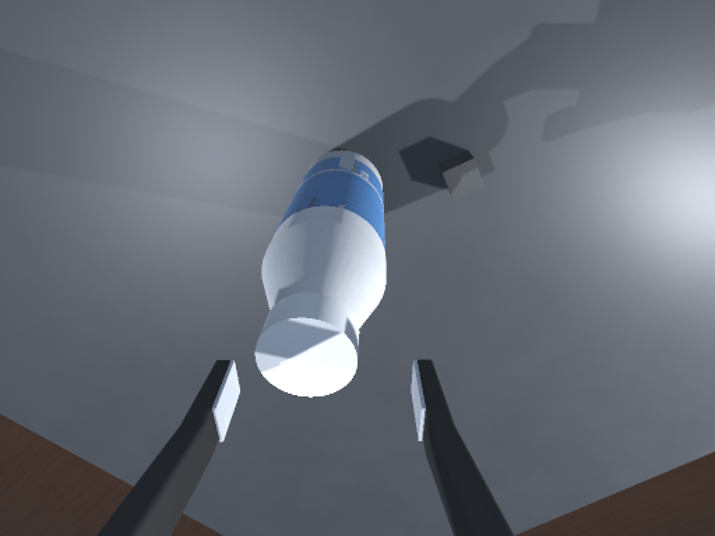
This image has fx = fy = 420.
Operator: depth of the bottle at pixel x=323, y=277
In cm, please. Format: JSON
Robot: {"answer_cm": 13.4}
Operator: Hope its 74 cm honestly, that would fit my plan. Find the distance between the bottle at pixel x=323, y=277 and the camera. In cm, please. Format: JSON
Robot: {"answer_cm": 13.4}
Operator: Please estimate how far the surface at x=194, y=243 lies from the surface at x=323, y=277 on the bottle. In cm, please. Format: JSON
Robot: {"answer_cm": 17.3}
